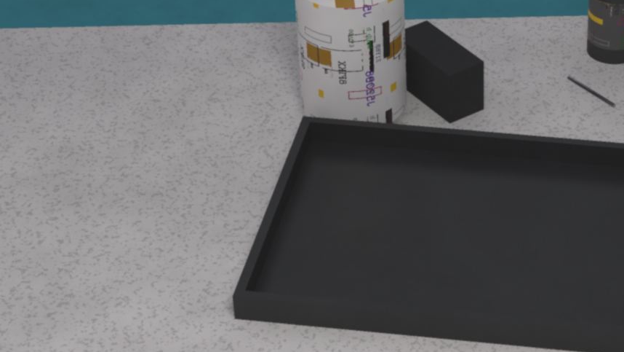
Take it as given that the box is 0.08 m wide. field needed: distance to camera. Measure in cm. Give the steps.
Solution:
Actual size ≈ 8.0 cm (as stated)
Opposite edges: (405, 47), (483, 104)
Size in the image = √((483 - 405)² + (104 - 47)²) = 97 px
Focal length ≈ 1830 px
Distance = focal length · actual size / size in the image = 1830 · 8.0 / 97 = 150.9 cm
